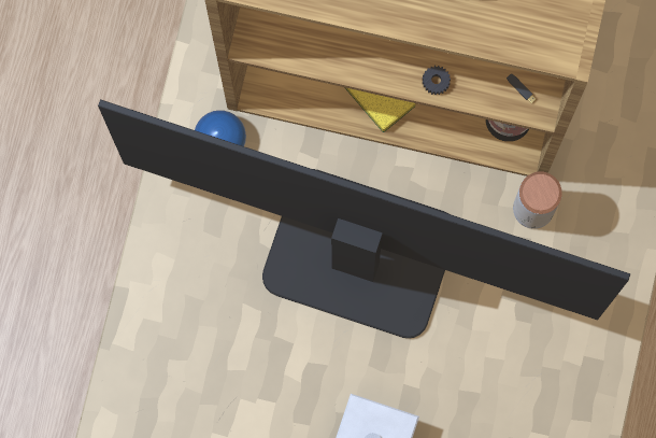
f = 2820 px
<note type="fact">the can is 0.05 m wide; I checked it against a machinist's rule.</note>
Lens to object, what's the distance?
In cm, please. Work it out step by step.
Actual size: about 5.0 cm, as given
Edges: (518, 191), (556, 208)
Size in the image = sqrt((556 - 518)^2 + (208 - 191)^2) = 42 px
Depth = focal length * actual size / size in the image = 2820 * 5.0 / 42 = 335.7 cm
